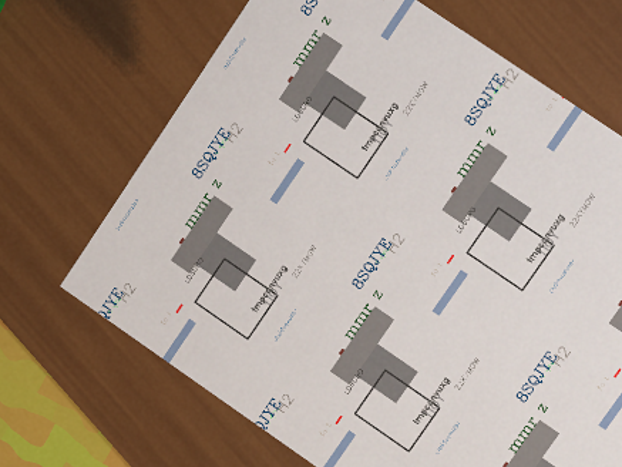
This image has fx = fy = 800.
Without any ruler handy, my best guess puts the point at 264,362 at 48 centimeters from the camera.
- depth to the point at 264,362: 38.6 centimeters
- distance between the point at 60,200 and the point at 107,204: 2.4 centimeters
